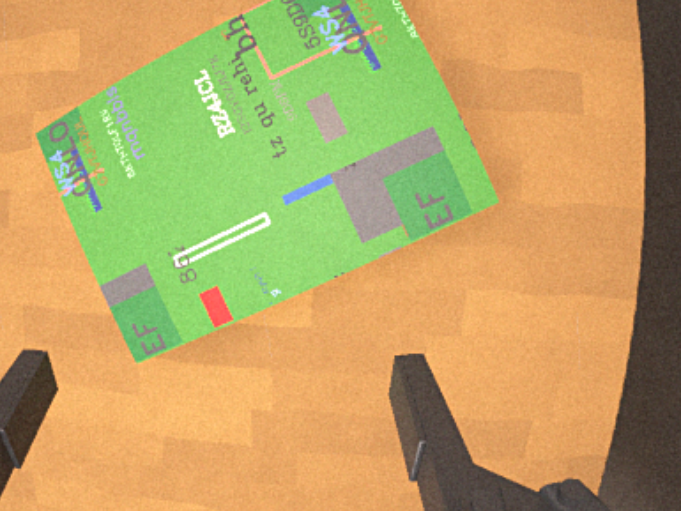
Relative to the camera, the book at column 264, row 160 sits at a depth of 22.8 cm.
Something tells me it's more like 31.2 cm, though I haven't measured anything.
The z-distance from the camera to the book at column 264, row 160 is 22.8 cm.
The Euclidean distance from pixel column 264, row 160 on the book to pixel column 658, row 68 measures 73 cm.
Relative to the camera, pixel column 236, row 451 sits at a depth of 25.6 cm.
